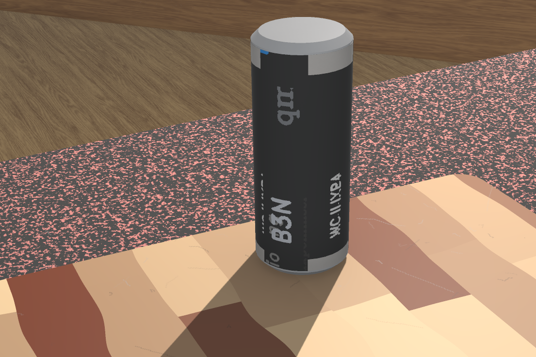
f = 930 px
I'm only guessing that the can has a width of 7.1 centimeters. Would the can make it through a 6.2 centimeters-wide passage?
Yes
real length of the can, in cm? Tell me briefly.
About 13.9 centimeters, I think.
